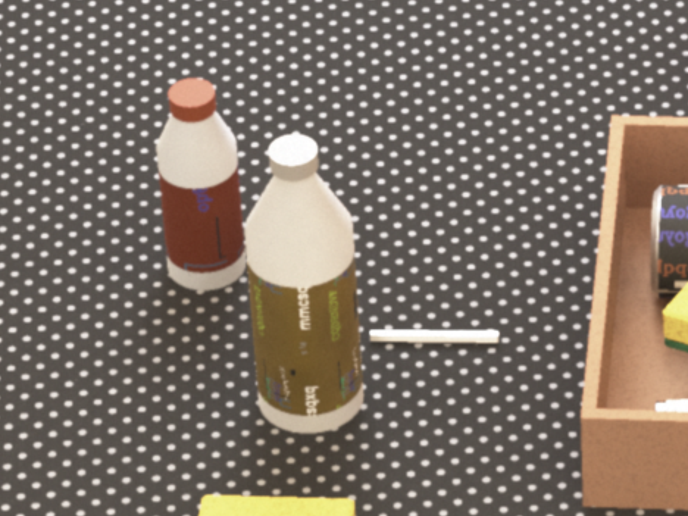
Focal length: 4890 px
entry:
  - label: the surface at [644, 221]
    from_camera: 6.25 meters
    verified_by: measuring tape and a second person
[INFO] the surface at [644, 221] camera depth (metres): 6.25
